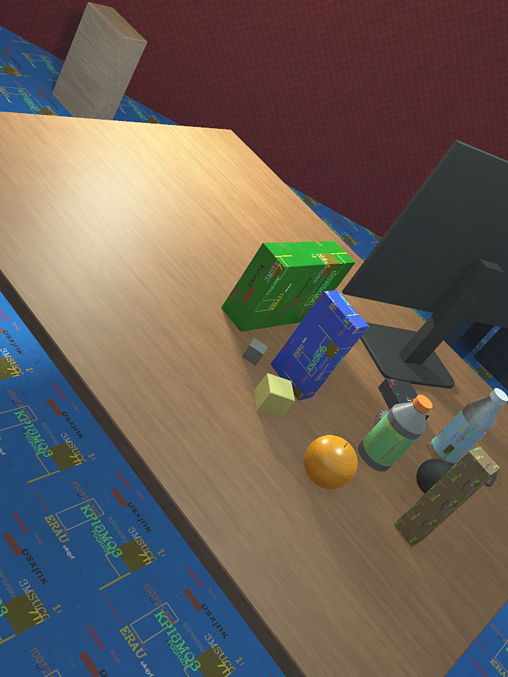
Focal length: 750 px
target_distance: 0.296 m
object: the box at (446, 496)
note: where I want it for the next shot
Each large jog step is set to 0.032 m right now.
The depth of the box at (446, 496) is 1.134 m.
